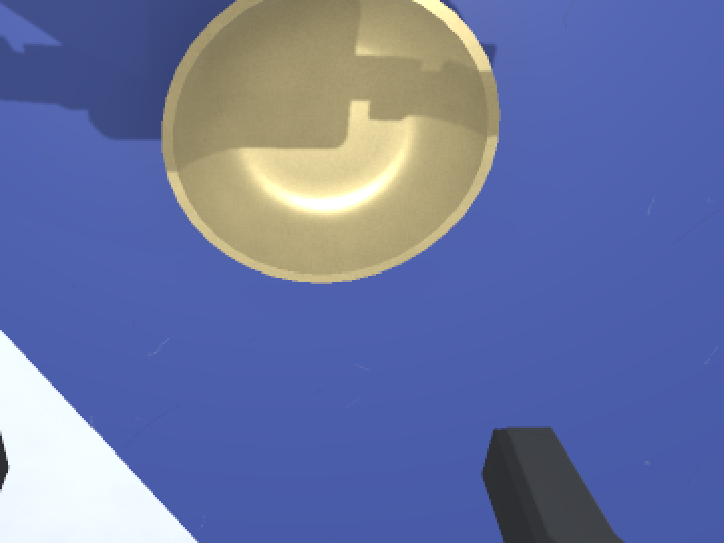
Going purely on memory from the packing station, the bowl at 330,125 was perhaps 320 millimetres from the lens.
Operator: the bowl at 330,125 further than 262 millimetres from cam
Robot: No.
